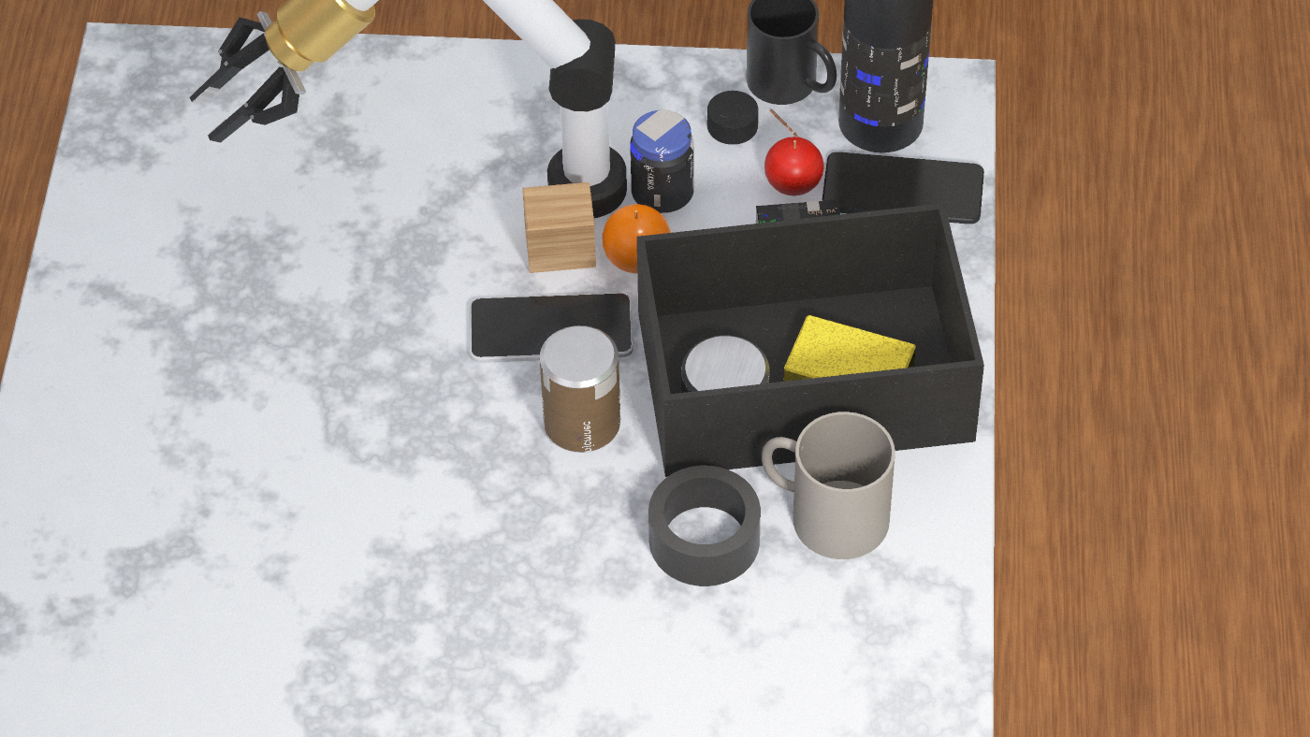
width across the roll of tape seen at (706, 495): 0.3 feet
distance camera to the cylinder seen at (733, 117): 11 feet
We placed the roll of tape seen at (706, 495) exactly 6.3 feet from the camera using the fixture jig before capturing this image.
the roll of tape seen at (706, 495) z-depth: 6.3 feet
